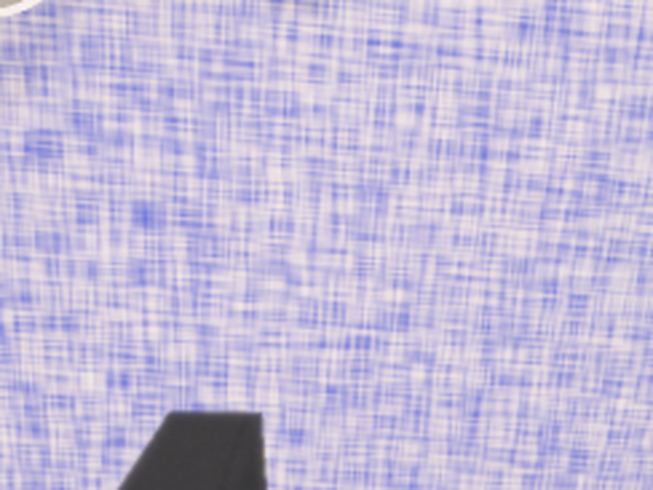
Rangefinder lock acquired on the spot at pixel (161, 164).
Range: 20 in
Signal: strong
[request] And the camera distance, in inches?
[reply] 20 in.
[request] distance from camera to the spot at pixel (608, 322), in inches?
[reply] 20.5 in.
